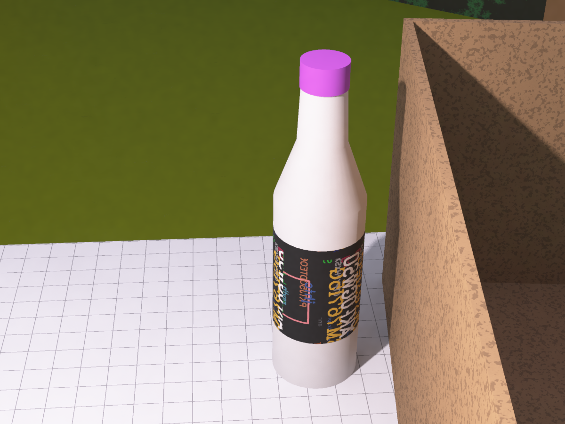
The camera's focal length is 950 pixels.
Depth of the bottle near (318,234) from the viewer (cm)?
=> 58.5 cm
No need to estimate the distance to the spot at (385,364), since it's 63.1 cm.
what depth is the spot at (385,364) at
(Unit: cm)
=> 63.1 cm
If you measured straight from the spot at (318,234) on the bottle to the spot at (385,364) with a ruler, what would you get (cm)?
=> 13.1 cm
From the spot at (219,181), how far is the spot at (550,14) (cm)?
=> 90.8 cm
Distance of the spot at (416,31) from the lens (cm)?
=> 60.2 cm
